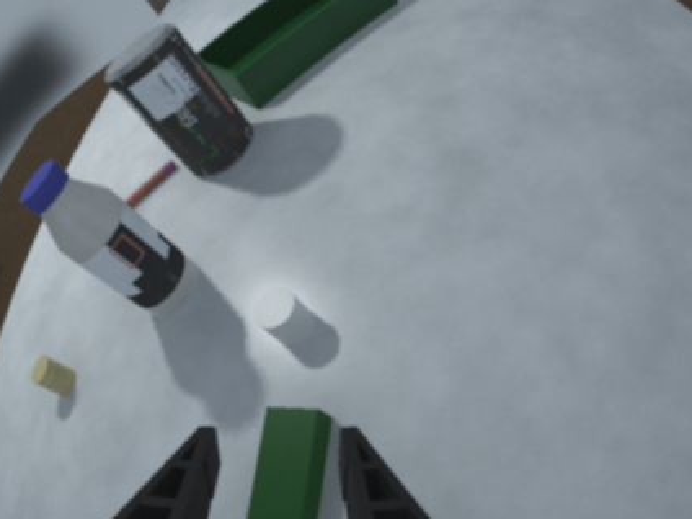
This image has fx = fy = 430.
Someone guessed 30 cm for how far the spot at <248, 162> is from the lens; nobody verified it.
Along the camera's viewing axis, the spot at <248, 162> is 33.5 cm out.
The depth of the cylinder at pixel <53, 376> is 26.3 cm.
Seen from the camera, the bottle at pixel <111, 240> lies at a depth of 22.1 cm.
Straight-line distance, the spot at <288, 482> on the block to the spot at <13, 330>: 39.5 cm.
